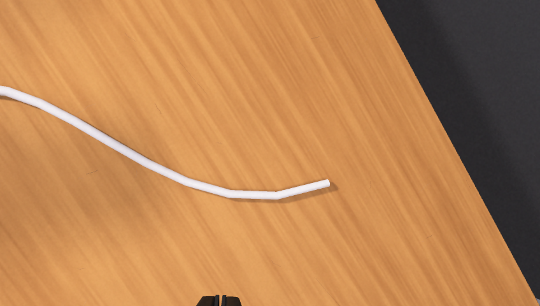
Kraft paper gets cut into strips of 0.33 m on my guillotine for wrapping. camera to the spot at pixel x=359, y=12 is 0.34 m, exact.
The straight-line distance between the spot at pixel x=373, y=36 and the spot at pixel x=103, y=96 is 0.217 m.
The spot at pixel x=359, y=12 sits 0.34 m from the camera.
